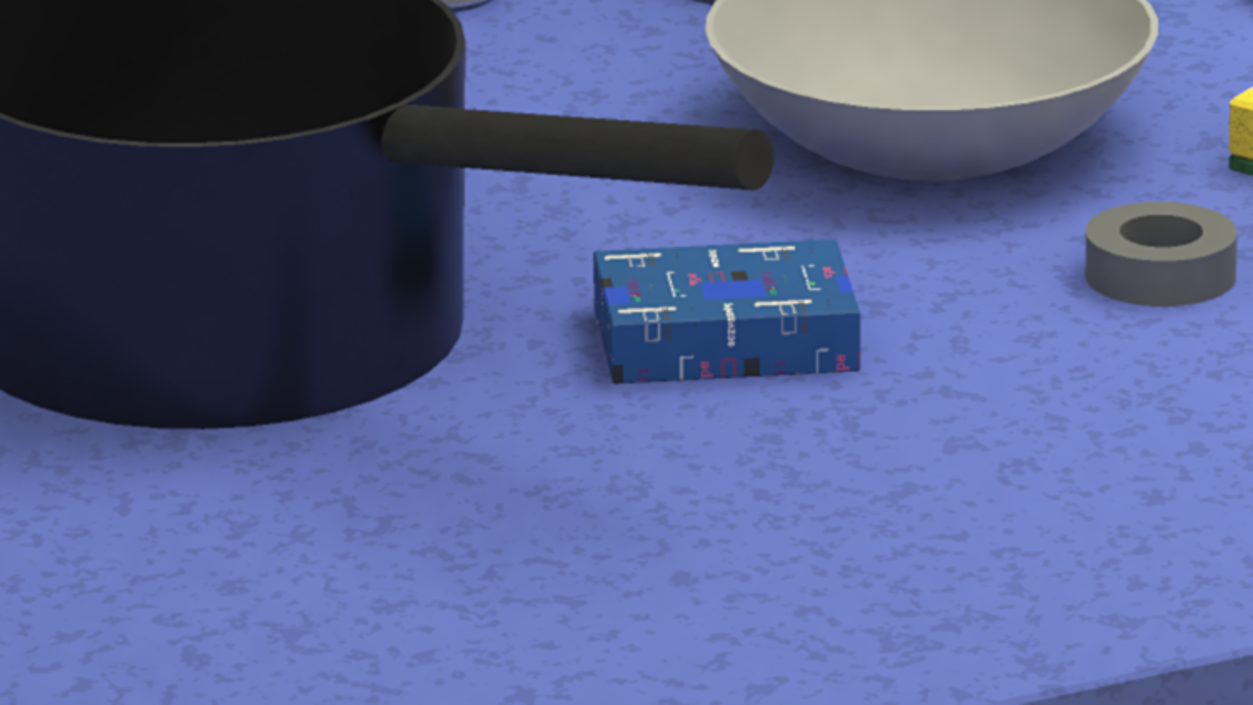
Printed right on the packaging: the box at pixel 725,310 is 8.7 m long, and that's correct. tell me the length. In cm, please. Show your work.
8.7 m can't be right, so I'll go by the picture.
Distance from the camera ≈ 308.7 cm
Opposite edges: (597, 317), (857, 304)
Span in pixels = sqrt((857 - 597)^2 + (317 - 304)^2) = 260 px
Focal length ≈ 8240 px
True span = distance from the camera * span in pixels / focal length = 308.7 * 260 / 8240 = 9.7 cm
